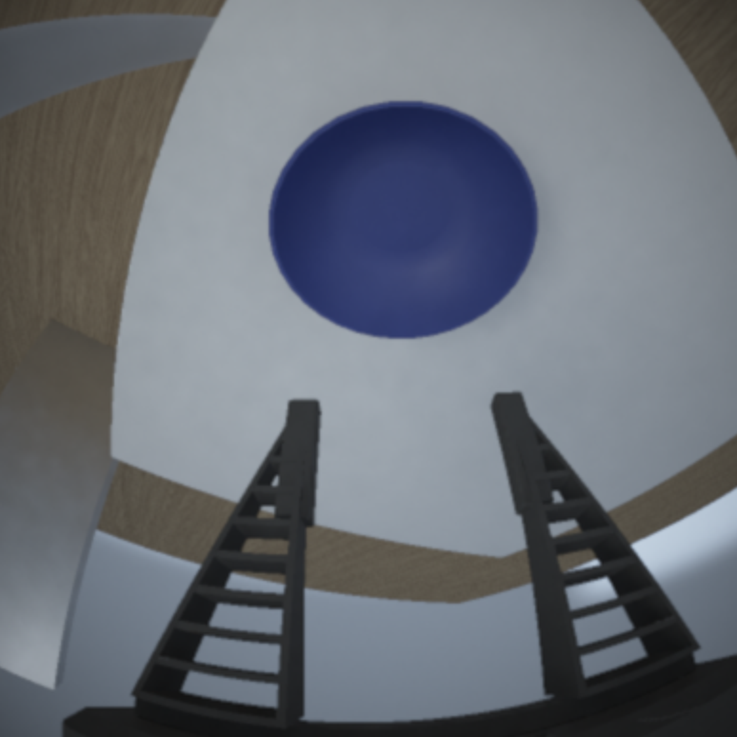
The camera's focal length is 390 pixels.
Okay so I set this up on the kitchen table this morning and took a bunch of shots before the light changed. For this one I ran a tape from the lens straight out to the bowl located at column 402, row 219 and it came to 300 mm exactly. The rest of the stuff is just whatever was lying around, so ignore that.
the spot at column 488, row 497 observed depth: 697 mm
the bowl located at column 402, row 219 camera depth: 300 mm
